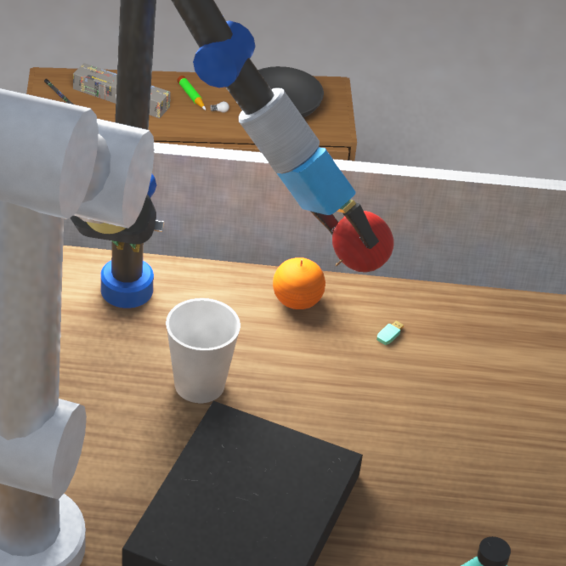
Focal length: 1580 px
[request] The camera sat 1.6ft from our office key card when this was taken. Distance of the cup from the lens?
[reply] 6ft
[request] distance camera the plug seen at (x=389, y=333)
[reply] 7ft
